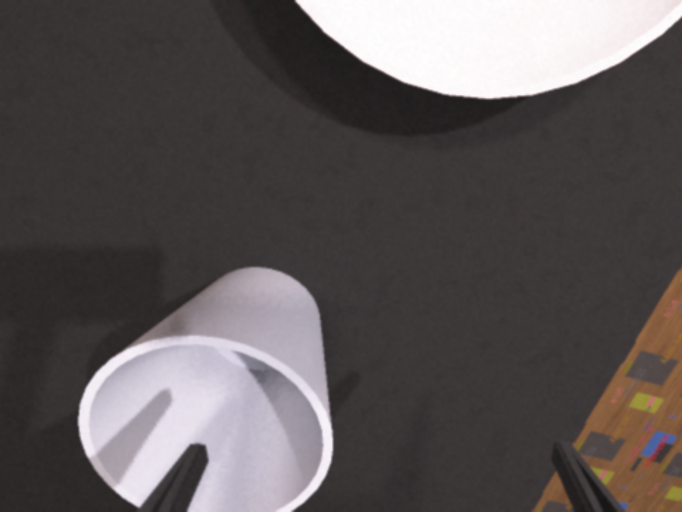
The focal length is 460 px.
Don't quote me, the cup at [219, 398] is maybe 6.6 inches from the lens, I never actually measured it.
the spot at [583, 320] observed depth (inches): 8.5
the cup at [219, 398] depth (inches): 8.4
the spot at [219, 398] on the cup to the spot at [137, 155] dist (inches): 4.4
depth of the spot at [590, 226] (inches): 7.8
